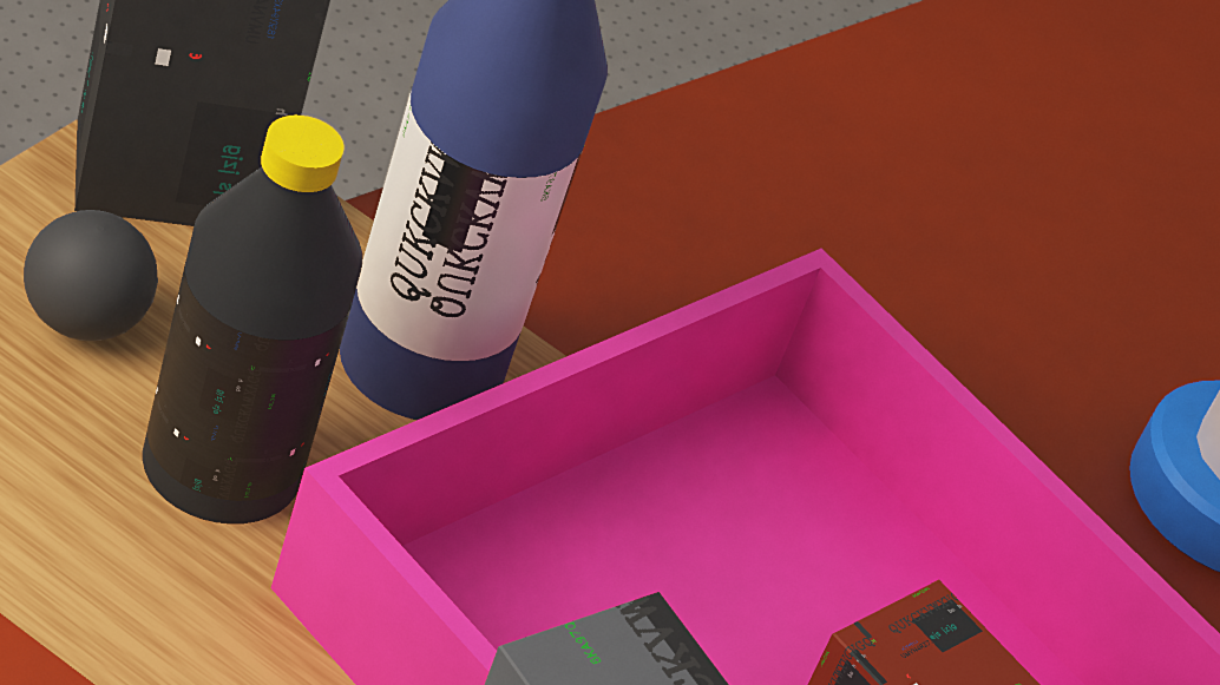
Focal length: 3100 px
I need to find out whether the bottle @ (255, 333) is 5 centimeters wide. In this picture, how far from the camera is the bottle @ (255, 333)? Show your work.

Physical size ≈ 6.7 cm
Edges: (177, 298), (341, 339)
Apparent size = √((341 - 177)² + (339 - 298)²) = 169 px
Depth = focal length · physical size / apparent size = 3100 · 6.7 / 169 = 122.9 cm
